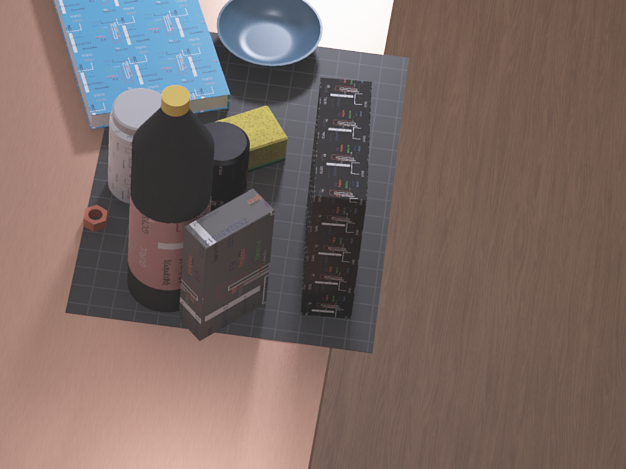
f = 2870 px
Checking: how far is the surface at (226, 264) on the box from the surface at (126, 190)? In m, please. I get 0.22 metres.
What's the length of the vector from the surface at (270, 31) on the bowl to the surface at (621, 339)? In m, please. 0.9 metres or so.
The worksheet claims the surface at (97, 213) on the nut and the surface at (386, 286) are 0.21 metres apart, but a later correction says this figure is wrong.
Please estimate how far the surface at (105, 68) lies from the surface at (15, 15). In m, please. 0.16 metres
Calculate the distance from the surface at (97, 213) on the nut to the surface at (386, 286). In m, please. Straight line: 0.94 metres.
